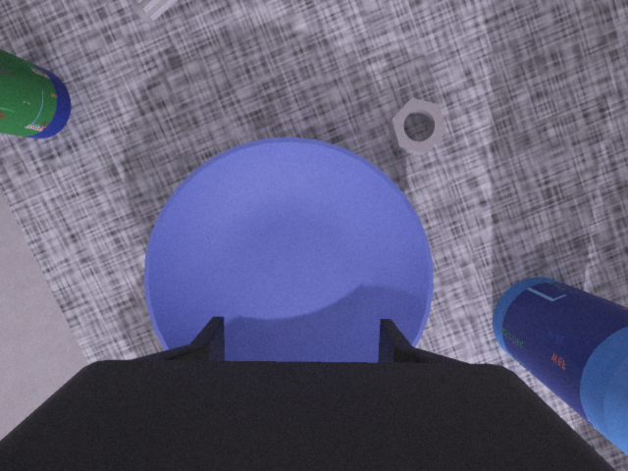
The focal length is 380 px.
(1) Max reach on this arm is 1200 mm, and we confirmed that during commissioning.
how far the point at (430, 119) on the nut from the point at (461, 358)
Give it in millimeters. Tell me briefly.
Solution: approx 178 mm
